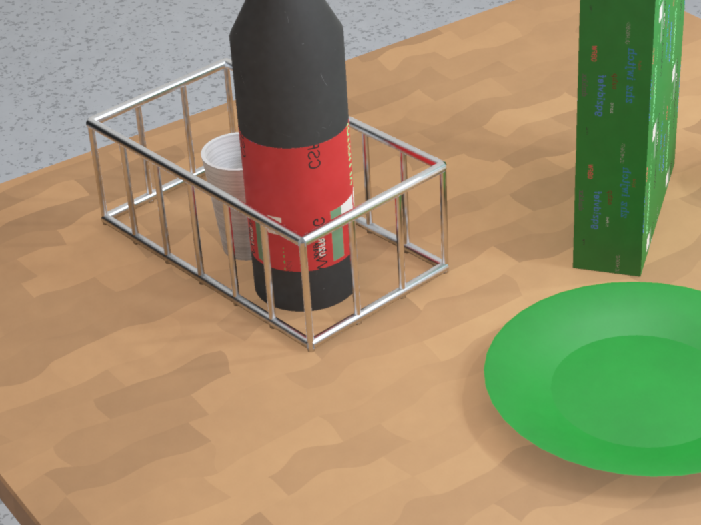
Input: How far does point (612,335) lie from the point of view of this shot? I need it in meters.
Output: 1.31 meters
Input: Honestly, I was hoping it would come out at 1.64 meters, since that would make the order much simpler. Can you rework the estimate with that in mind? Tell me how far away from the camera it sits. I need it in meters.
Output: 1.31 meters
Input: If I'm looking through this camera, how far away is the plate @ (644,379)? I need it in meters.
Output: 1.27 meters
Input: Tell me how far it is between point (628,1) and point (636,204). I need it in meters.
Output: 0.18 meters
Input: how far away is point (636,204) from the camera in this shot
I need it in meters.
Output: 1.35 meters
